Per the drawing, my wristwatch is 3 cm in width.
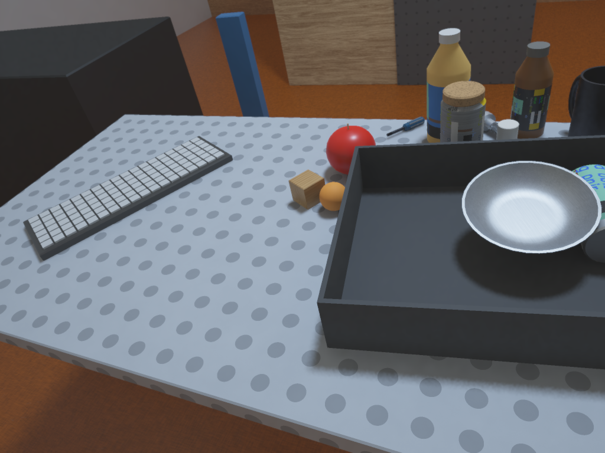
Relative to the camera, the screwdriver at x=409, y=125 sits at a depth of 82 cm.
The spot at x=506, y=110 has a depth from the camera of 229 cm.
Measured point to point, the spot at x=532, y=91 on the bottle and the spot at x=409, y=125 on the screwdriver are 20 cm apart.
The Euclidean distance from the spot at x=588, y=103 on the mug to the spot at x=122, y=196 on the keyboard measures 74 cm.
